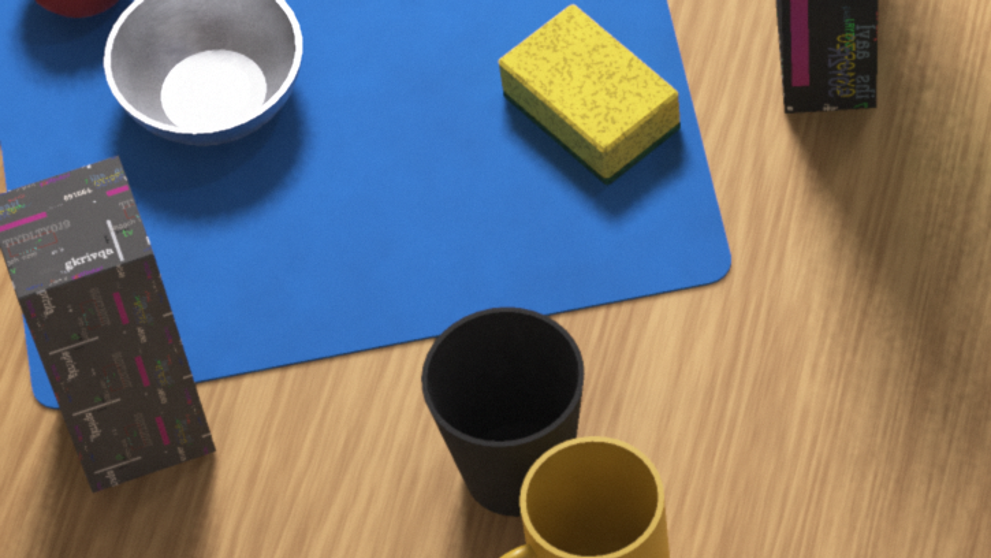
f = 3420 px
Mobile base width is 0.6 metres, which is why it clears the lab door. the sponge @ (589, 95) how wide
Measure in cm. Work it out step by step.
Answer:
Distance: about 196.0 cm
Edges: (552, 137), (628, 49)
Apparent span = sqrt((628 - 552)^2 + (137 - 49)^2) = 116 px
Actual span = distance * apparent span / focal length = 196.0 * 116 / 3420 = 6.6 cm
